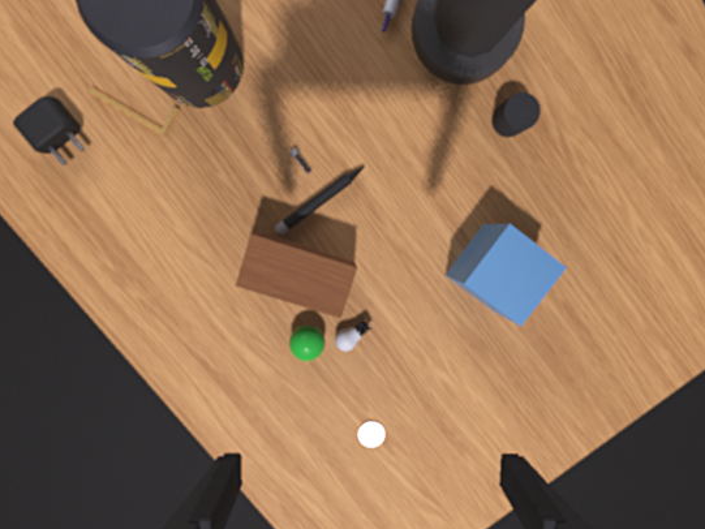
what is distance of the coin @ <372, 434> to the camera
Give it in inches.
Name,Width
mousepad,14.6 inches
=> About 14.9 inches.
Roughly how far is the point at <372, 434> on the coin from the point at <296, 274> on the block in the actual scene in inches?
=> About 6.9 inches.
